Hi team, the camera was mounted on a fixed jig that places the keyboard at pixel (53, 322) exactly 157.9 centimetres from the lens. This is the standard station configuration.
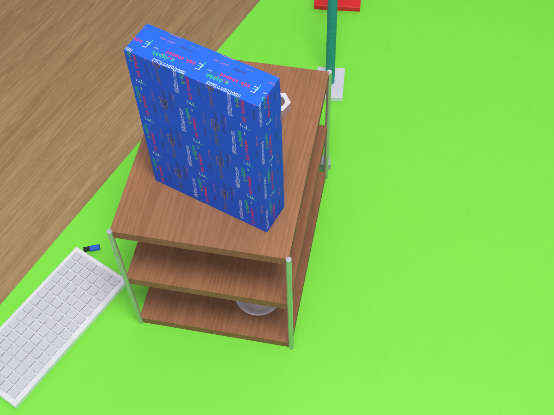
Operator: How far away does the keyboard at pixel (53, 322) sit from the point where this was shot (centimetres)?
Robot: 157.9
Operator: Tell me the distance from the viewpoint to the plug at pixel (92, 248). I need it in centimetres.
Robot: 167
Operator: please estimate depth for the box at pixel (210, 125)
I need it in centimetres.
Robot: 117
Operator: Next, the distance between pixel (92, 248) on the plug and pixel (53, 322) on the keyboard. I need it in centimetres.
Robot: 16.4
